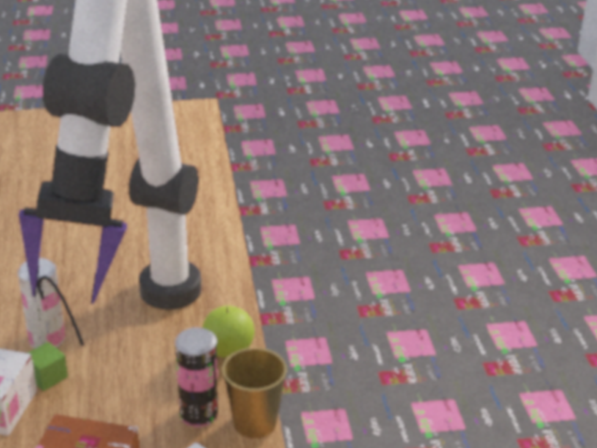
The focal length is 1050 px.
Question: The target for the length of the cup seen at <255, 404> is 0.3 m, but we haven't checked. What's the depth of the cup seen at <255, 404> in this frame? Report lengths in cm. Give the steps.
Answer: True span ~ 11.6 cm
Edge pixels: (254, 348), (254, 437)
Span in pixels = 437 - 348 = 89 px
Depth = focal length * true span / span in pixels = 1050 * 11.6 / 89 = 136.9 cm
